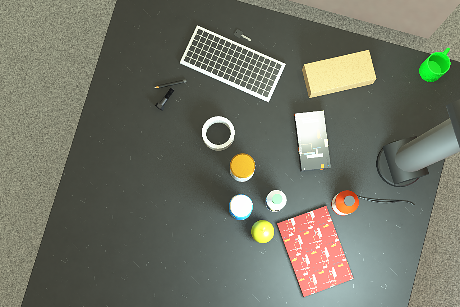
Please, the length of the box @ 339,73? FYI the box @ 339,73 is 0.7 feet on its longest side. 0.7 feet.
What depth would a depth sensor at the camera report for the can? 8 feet.
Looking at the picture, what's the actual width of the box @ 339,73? 0.3 feet.
